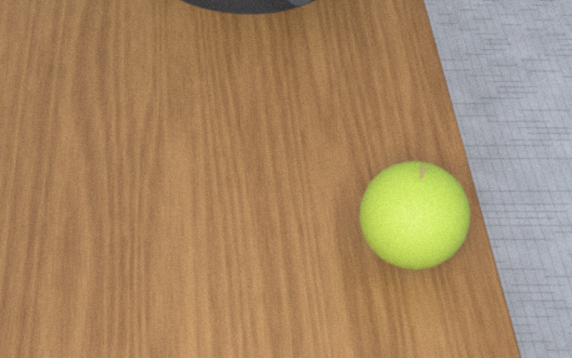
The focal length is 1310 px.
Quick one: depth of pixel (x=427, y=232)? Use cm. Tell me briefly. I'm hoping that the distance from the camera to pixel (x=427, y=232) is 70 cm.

The depth of pixel (x=427, y=232) is 91.2 cm.

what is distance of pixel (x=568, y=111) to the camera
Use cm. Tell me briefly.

The distance between the lens and pixel (x=568, y=111) is 221.9 cm.

